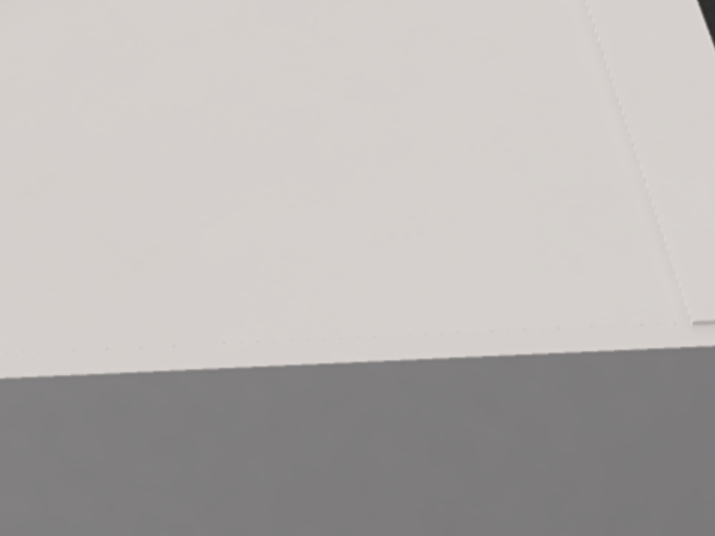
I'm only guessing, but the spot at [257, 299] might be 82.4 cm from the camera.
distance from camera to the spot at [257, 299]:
44.6 cm.
